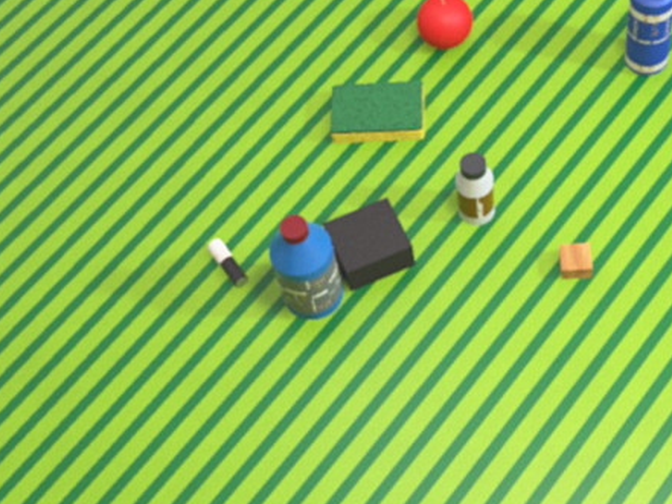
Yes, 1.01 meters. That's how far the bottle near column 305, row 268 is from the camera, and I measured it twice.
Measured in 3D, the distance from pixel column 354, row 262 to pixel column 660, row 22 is 0.33 meters.
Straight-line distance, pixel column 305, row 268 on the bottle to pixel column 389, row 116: 0.2 meters.
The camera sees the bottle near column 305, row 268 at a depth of 1.01 meters.
